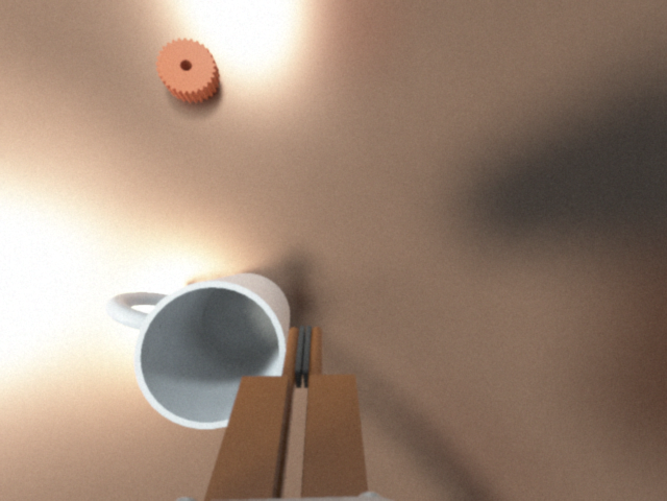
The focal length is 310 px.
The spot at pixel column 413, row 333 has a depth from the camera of 10.7 inches.
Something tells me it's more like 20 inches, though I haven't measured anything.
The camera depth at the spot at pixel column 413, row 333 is 10.7 inches.
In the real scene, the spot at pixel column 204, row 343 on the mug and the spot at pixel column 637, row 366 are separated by 15.7 inches, point to point.
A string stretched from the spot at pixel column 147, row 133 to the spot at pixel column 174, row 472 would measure 10.8 inches.
